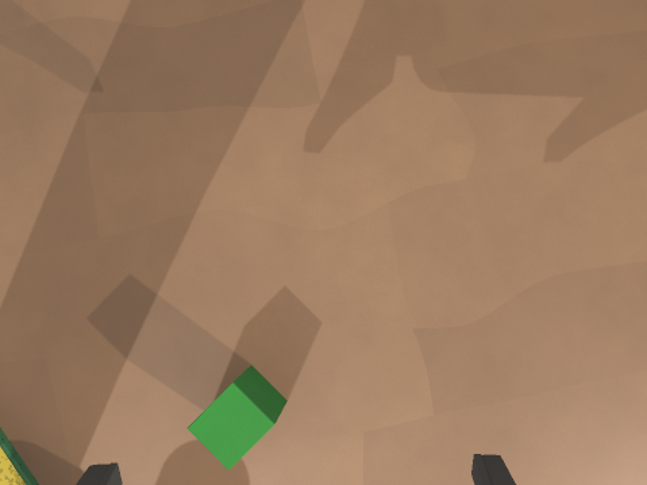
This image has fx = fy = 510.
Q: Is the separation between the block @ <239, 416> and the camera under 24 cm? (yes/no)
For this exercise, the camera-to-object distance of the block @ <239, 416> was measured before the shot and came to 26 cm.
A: No.
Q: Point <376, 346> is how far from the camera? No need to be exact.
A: About 30 cm.
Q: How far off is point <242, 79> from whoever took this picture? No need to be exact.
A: About 31 cm.
